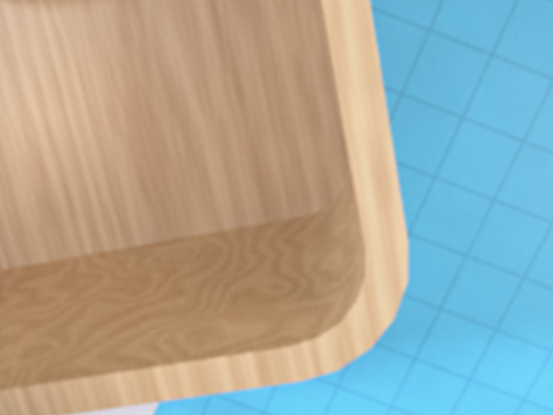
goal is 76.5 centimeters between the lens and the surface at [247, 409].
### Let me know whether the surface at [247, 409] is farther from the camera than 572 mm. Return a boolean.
False

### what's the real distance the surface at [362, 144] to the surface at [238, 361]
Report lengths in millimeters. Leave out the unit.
43

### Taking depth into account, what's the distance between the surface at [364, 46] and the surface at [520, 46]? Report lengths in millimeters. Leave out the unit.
93

